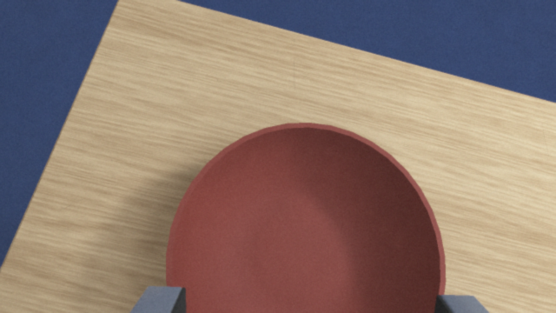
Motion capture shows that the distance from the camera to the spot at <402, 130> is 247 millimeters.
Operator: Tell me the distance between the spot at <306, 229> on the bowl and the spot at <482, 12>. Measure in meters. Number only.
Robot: 1.294
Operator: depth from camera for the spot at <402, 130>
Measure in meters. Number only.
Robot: 0.247
